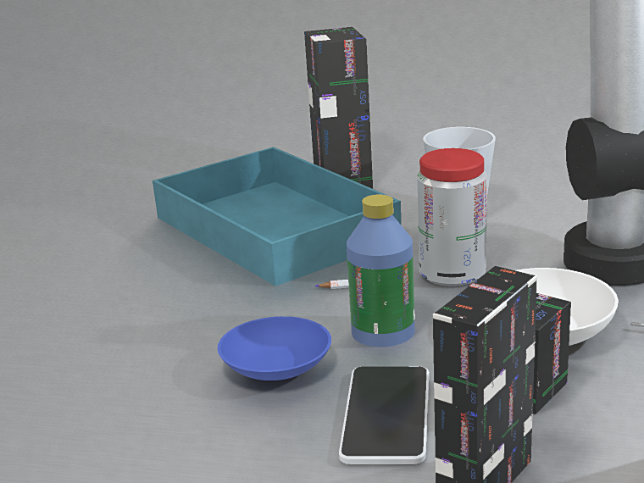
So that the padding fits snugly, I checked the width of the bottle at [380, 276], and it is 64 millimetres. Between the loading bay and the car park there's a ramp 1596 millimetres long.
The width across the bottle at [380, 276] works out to 64 millimetres.
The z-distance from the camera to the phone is 969 millimetres.
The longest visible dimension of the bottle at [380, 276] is 151 millimetres.
